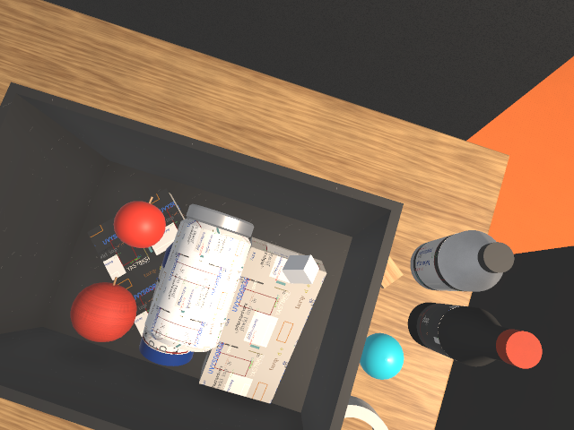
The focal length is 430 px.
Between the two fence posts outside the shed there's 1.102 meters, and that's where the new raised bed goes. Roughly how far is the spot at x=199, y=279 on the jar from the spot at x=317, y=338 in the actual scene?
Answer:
0.24 meters.
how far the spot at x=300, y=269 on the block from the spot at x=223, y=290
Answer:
0.085 meters.
